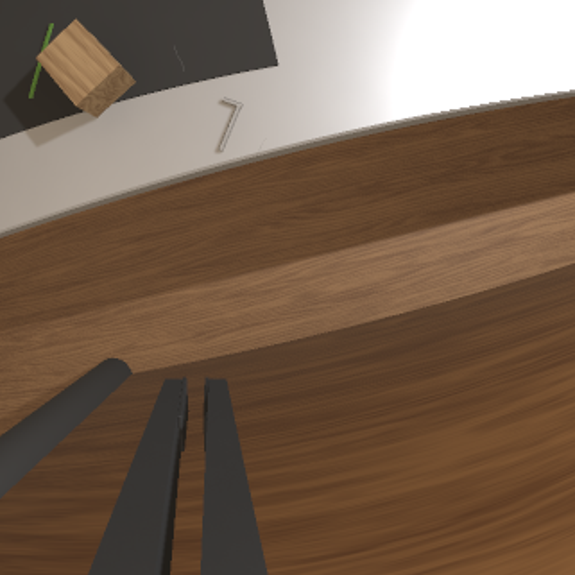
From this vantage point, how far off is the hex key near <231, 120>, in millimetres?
about 315 mm
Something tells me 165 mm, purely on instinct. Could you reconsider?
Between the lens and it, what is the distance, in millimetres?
about 315 mm
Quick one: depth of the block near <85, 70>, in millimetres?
about 272 mm
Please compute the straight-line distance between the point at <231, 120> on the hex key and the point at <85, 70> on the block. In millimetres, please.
about 110 mm
